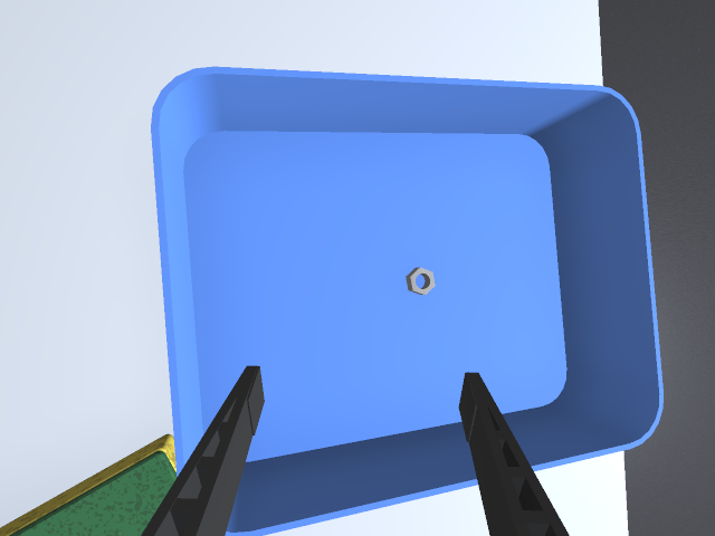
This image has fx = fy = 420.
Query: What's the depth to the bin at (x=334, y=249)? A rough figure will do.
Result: 10 inches
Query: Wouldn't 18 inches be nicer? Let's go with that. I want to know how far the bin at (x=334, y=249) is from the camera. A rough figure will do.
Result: 10 inches
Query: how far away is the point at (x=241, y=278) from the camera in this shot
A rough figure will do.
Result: 10 inches
